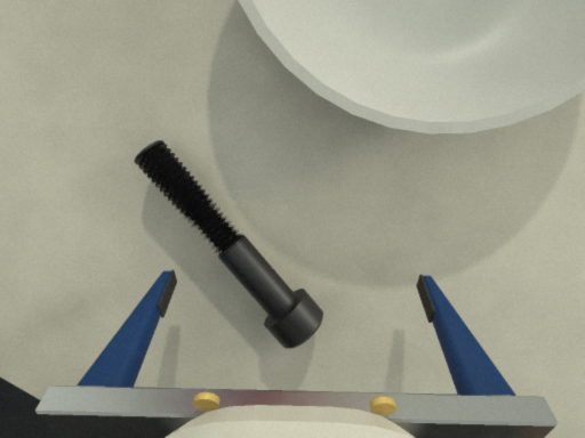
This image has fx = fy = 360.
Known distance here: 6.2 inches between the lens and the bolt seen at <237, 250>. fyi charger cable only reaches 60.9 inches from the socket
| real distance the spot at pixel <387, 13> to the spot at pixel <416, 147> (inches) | 2.3 |
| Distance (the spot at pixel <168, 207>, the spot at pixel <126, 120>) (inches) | 1.8 |
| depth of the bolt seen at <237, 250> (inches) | 6.2 |
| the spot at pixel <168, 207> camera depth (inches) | 6.9 |
